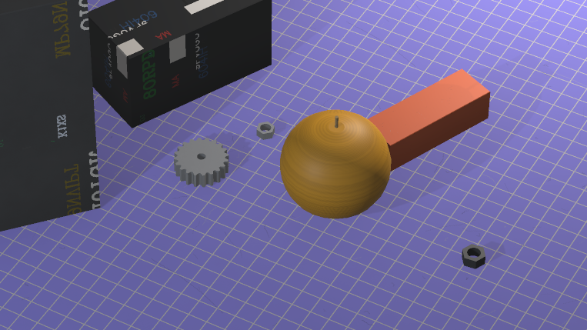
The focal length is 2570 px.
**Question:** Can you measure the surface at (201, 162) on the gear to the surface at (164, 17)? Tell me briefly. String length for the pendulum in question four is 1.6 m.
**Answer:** Looks like 0.12 m.

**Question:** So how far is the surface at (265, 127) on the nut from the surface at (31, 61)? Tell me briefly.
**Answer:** Roughly 0.25 m in a straight line.

